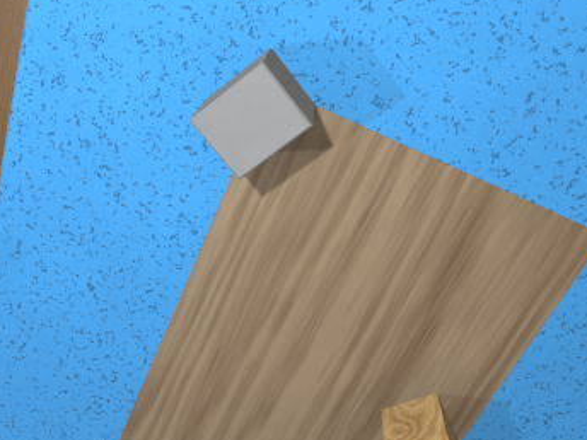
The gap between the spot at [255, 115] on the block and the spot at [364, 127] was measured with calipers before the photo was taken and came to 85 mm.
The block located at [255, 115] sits 355 mm from the camera.
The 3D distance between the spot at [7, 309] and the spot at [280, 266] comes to 202 mm.
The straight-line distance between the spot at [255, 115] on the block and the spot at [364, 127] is 85 mm.
